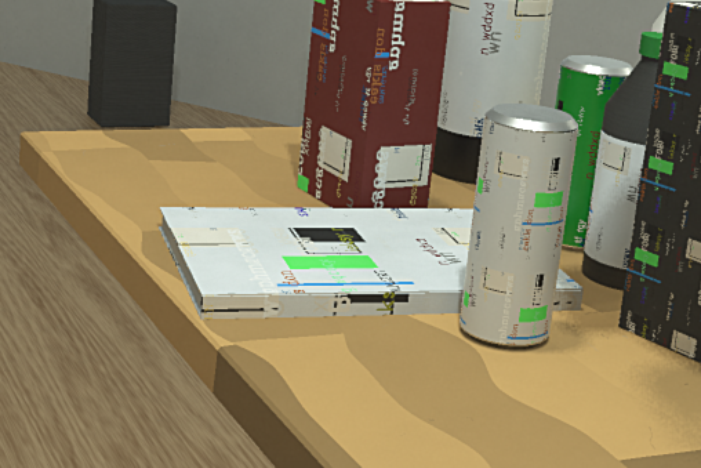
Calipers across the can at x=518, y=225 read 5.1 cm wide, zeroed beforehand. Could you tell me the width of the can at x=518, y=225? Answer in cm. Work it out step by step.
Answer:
Real size = 5.1 cm (as stated)
No estimate is needed, so the answer is 5.1 cm.
